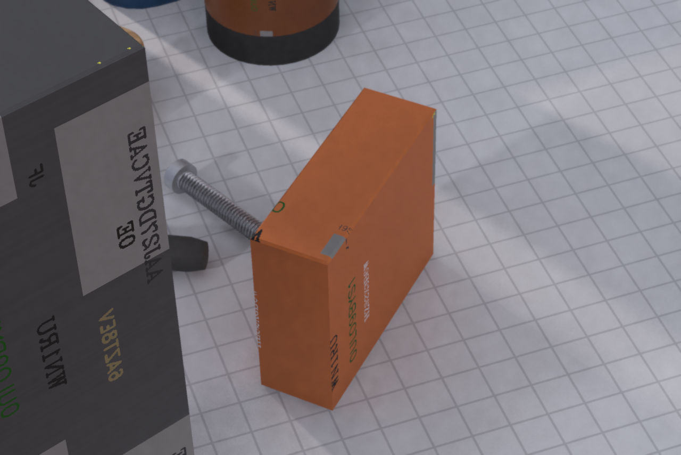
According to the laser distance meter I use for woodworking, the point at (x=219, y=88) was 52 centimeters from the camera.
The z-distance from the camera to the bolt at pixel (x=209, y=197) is 47.6 centimeters.
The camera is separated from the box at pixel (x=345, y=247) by 40.2 centimeters.
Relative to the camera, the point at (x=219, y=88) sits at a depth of 52 centimeters.
